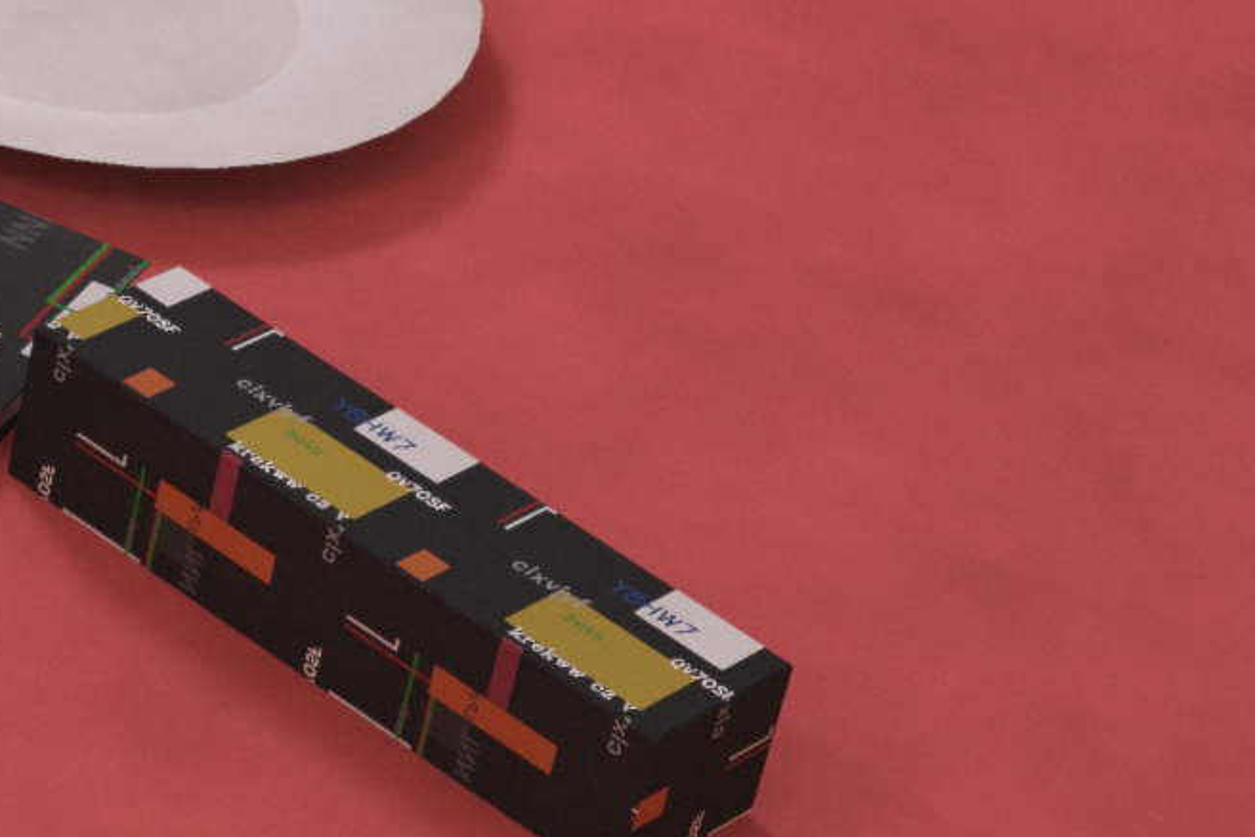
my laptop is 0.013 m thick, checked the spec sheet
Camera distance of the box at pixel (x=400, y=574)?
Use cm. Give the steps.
Real size ≈ 18.8 cm
Edge pixels: (32, 340), (751, 808)
Apparent size = √((751 - 32)² + (808 - 340)²) = 858 px
Focal length ≈ 5950 px
Depth = focal length · real size / apparent size = 5950 · 18.8 / 858 = 130.4 cm
